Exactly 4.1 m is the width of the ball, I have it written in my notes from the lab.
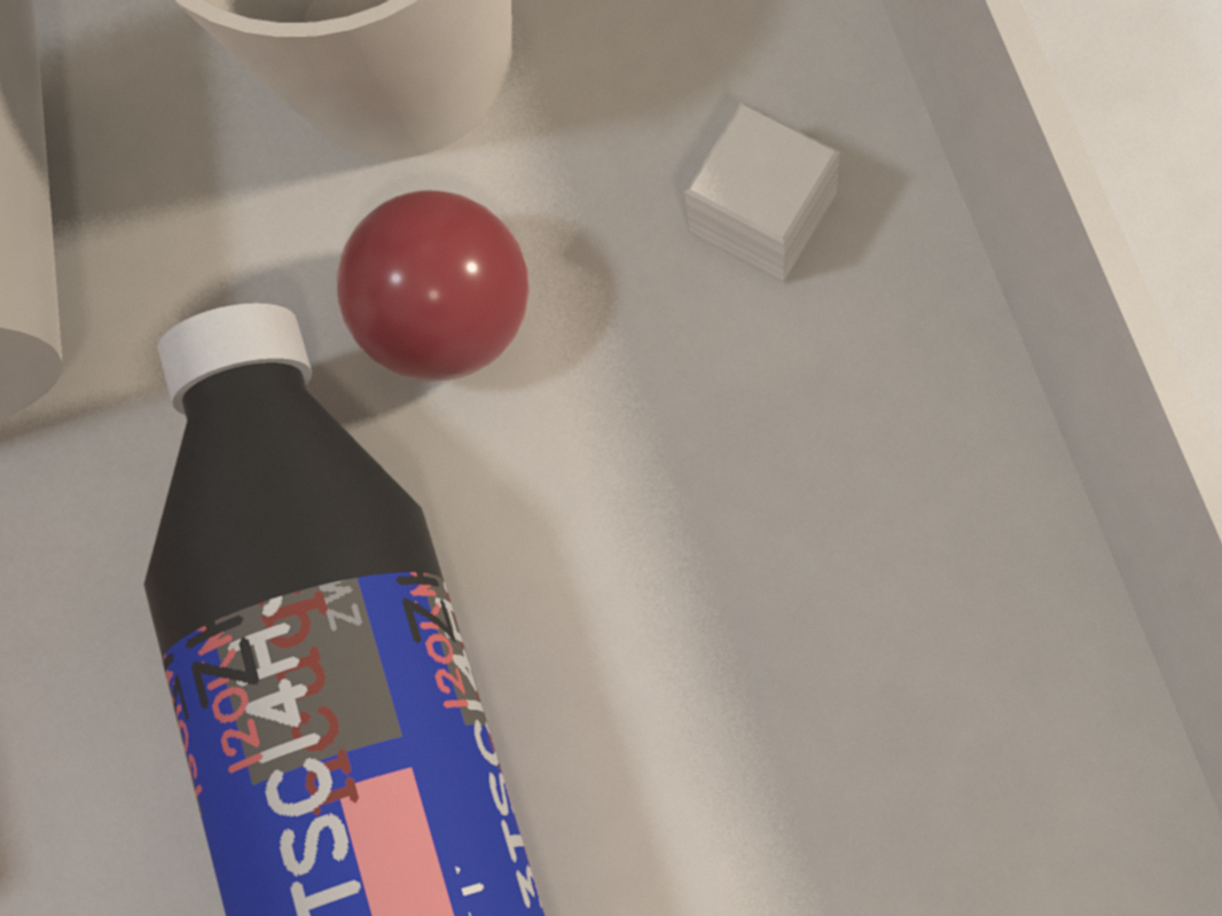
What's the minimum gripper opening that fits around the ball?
I think there's been a mix-up: it looks like 4.1cm, not 4.1 m.
